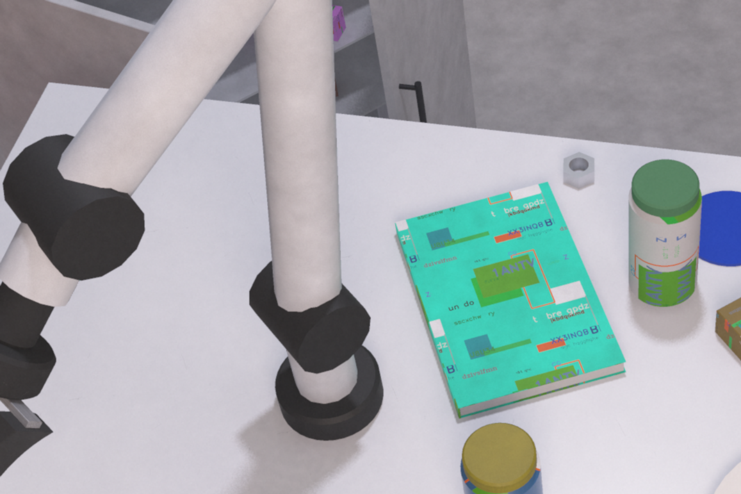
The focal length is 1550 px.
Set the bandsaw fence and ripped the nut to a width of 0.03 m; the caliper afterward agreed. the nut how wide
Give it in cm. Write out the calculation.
Actual size ≈ 3.0 cm (as stated)
Answer: 3.0 cm
